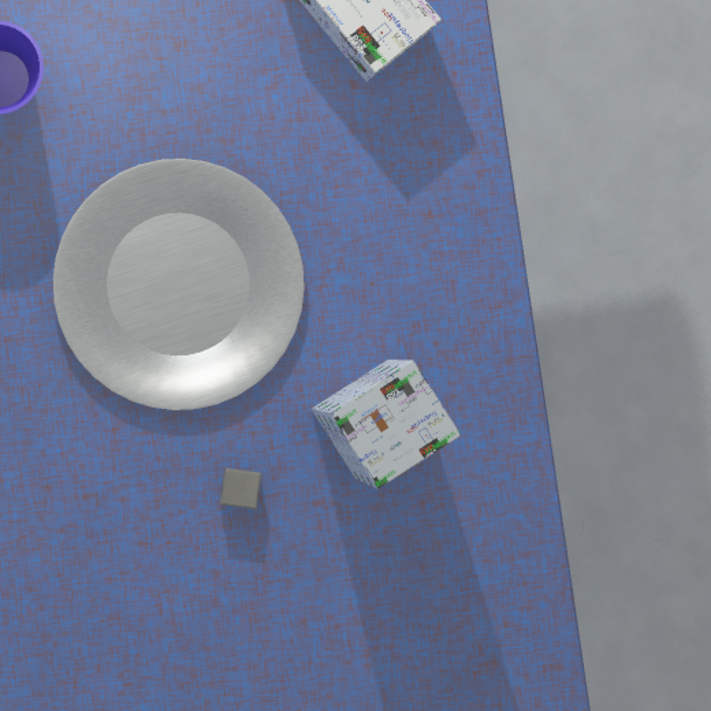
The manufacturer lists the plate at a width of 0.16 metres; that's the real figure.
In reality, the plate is 0.16 metres wide.
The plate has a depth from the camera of 1.85 metres.
